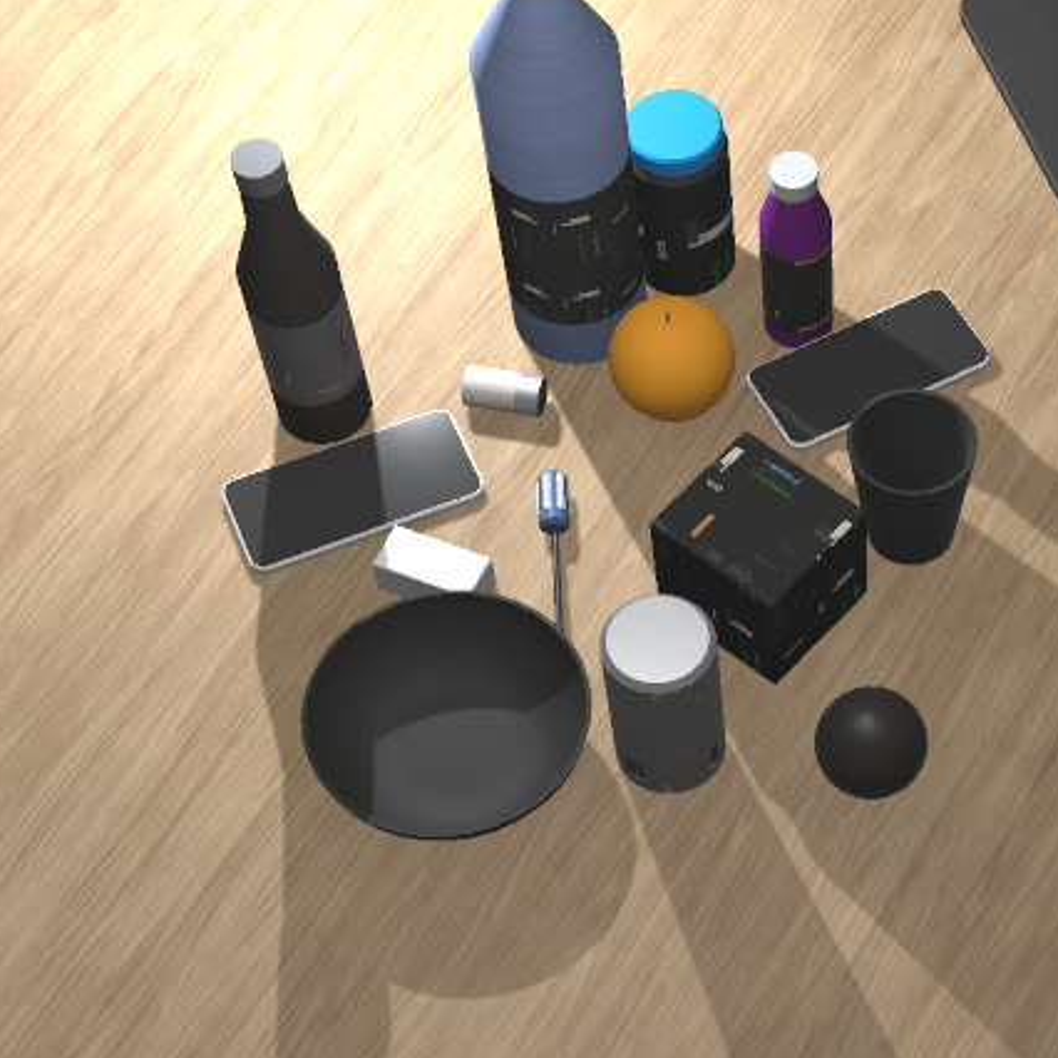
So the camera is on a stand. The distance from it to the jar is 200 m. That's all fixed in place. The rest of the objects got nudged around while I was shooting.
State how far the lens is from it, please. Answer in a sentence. I think there's been a mix-up: it looks like 1.76 m, not 200 m.
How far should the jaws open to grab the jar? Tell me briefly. The jar: about 0.06 m.
